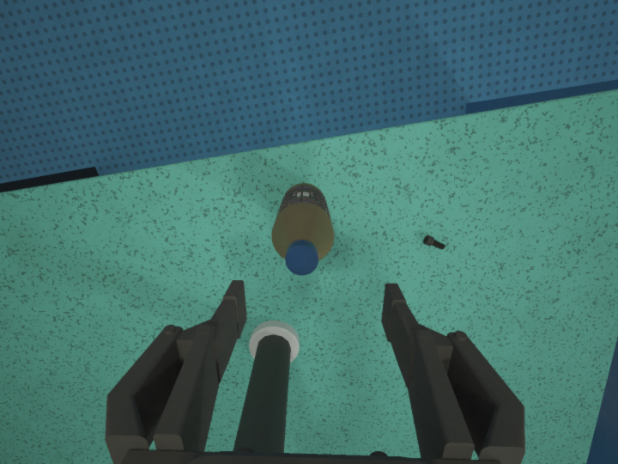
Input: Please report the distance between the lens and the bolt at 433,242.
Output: About 0.452 m
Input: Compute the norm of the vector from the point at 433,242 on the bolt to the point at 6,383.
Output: About 0.844 m
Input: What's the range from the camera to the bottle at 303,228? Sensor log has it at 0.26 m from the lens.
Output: 0.26 m
